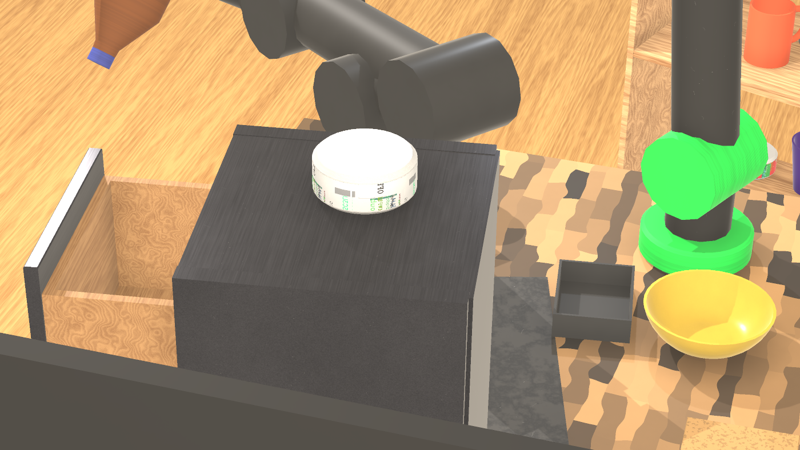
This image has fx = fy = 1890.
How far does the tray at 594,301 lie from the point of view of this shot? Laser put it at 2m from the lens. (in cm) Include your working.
Distance from the camera ≈ 200.0 cm (as stated)
There's nothing to calculate: the depth is 200.0 cm.
